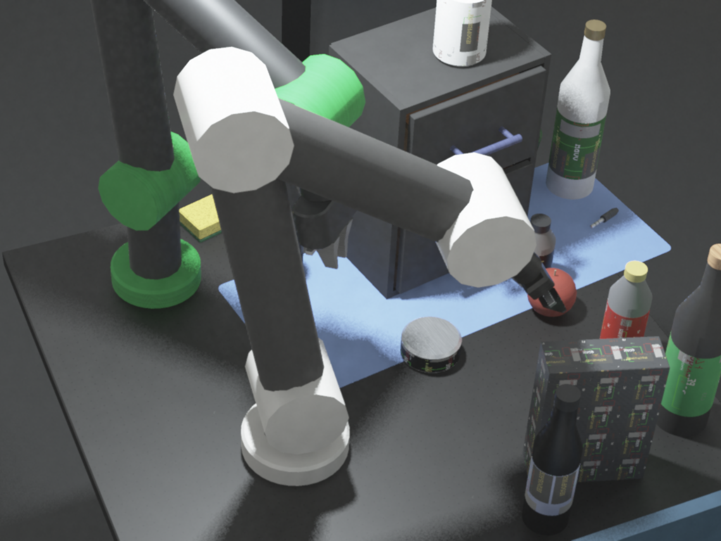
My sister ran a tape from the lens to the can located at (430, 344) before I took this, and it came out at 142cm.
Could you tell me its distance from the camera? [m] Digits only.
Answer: 1.42
